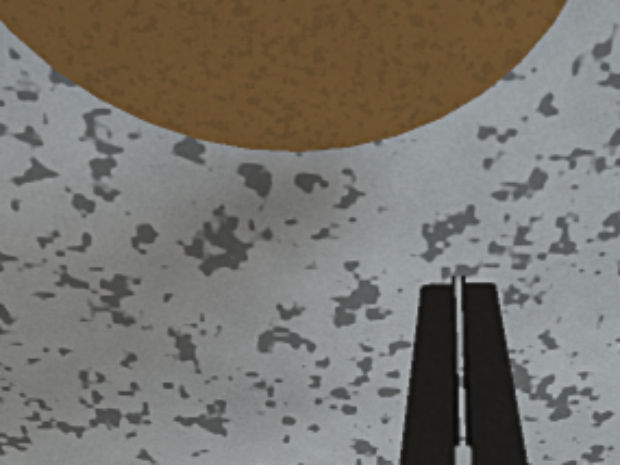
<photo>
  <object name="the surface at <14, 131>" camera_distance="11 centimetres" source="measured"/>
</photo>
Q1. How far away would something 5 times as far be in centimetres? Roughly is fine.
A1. 55

